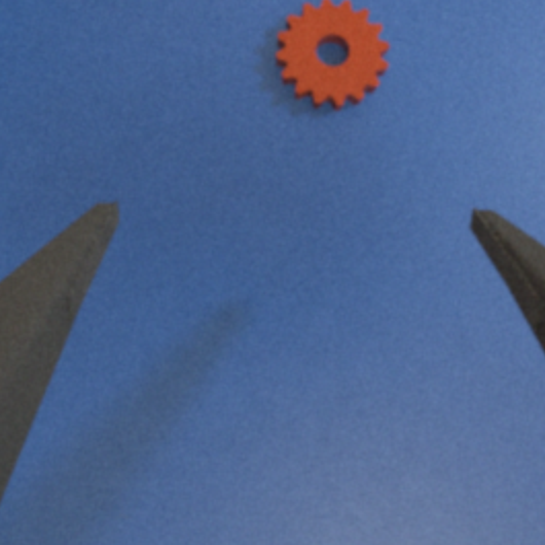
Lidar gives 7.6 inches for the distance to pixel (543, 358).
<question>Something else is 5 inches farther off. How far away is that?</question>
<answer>12.6 inches.</answer>
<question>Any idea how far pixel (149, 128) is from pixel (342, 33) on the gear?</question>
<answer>2.8 inches.</answer>
